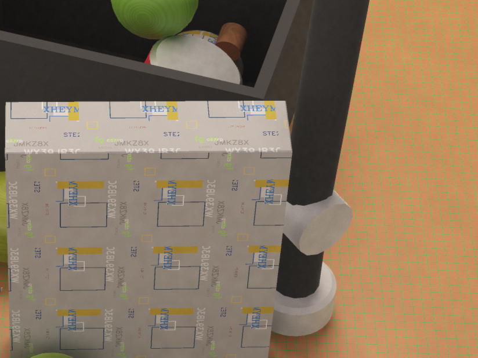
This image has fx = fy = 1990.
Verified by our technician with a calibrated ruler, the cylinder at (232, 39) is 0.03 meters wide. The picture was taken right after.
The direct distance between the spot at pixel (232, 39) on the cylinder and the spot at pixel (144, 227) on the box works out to 0.42 meters.
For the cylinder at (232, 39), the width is 0.03 meters.
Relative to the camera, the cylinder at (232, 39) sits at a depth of 2.23 meters.
